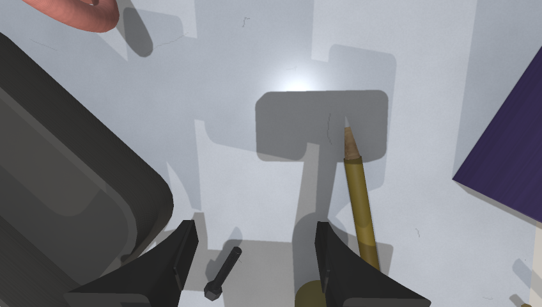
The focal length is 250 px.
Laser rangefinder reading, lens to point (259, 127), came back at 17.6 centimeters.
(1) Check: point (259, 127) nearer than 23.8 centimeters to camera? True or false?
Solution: true
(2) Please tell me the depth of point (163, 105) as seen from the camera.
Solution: 18.2 centimeters
